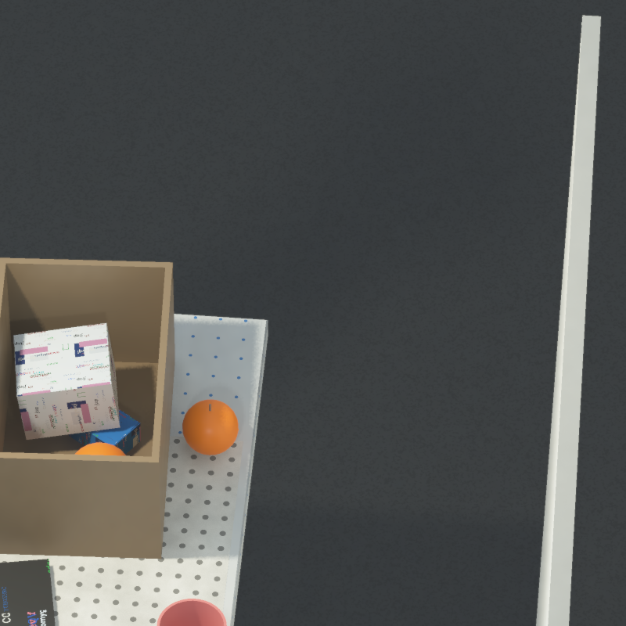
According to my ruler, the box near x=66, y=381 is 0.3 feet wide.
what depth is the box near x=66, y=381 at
~12.9 feet.
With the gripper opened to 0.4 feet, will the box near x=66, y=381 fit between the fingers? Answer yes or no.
Yes.
